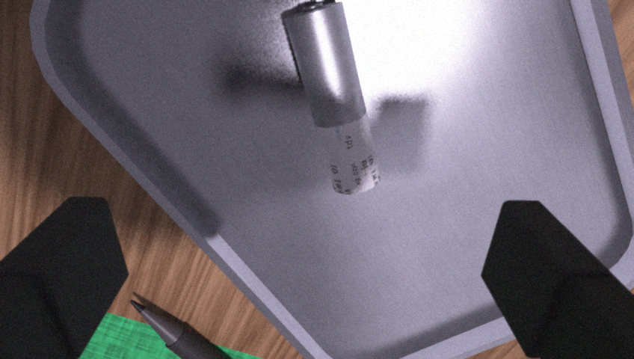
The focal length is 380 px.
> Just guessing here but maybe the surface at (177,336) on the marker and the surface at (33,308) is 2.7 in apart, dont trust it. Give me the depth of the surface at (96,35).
5.7 in
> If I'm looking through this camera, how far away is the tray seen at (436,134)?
6.4 in
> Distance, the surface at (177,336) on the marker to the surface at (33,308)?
6.3 in
